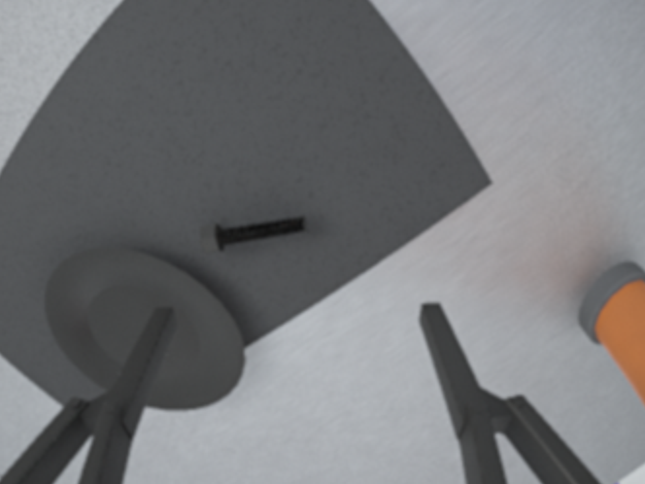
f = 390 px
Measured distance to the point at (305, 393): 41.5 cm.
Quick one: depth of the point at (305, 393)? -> 41.5 cm.
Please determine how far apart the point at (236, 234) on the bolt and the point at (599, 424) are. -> 69.4 cm.
